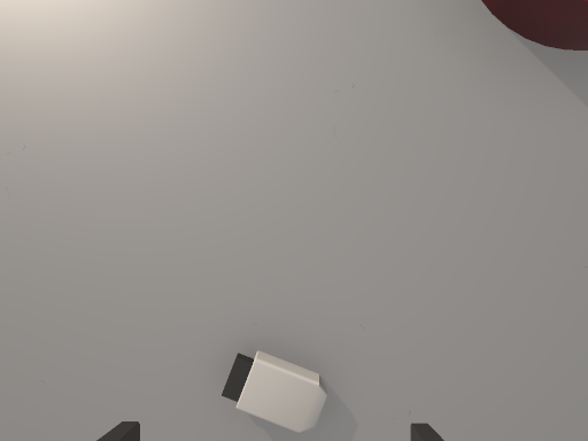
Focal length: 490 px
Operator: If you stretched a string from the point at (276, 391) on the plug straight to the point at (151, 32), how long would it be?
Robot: Roughly 18.2 centimetres
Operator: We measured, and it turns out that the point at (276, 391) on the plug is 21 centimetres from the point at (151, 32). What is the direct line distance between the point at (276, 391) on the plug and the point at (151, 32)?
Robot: 21 centimetres
